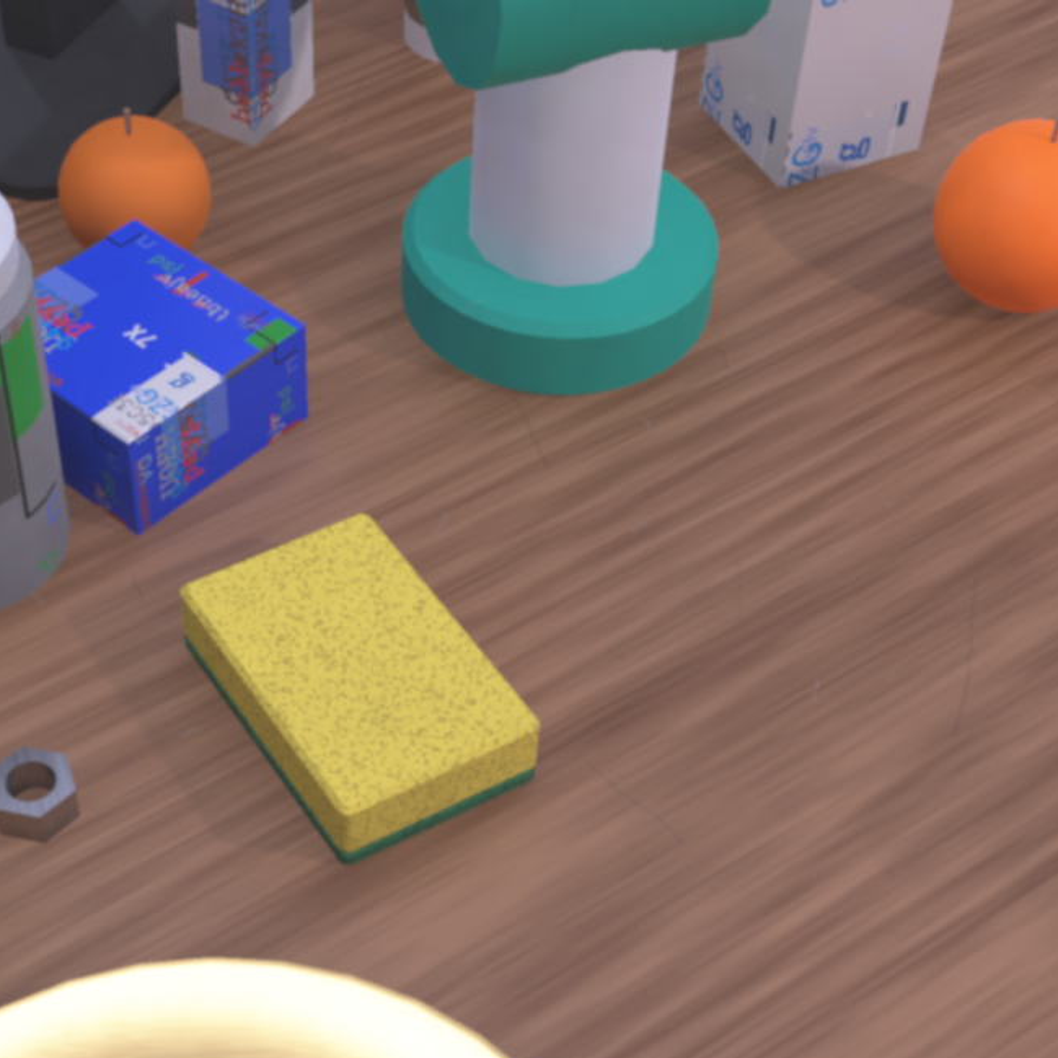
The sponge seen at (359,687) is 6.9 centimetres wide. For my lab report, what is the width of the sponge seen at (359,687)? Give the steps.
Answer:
True span ≈ 6.9 cm, as given
No estimate is needed, so the answer is 6.9 cm.
